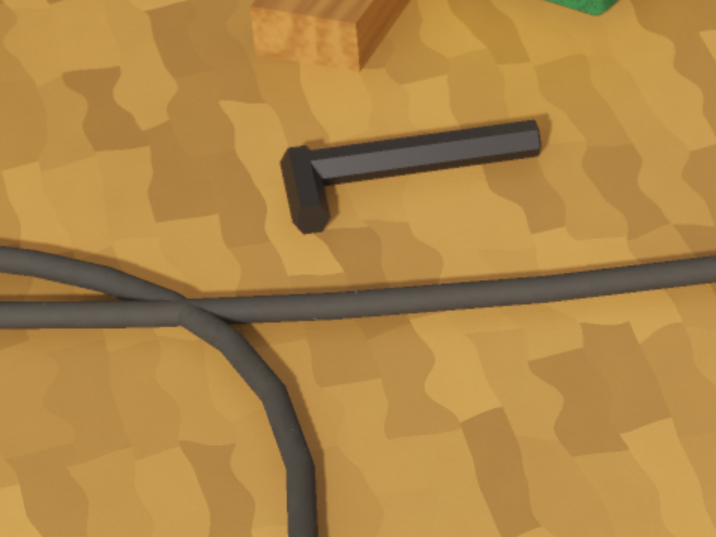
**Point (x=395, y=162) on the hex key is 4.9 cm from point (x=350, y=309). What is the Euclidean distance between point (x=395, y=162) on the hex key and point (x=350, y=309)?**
4.9 cm

